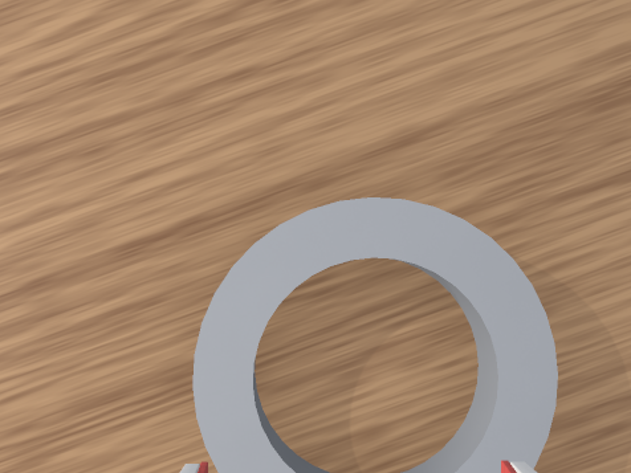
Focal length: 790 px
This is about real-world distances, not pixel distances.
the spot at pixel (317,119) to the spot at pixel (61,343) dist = 0.115 metres.
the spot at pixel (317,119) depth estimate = 0.267 metres.
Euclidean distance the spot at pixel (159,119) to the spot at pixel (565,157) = 0.137 metres.
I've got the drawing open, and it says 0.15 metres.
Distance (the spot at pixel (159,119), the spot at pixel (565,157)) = 0.15 metres.
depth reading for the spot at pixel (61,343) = 0.288 metres.
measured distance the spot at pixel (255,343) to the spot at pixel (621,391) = 0.14 metres.
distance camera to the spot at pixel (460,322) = 0.295 metres.
